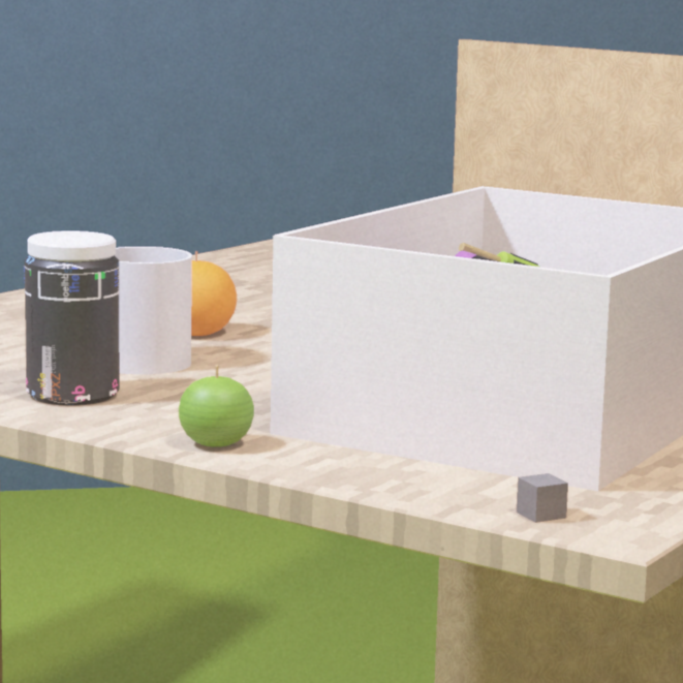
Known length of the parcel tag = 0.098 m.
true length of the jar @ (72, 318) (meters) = 0.15
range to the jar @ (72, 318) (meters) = 1.6
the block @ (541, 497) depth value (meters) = 1.35
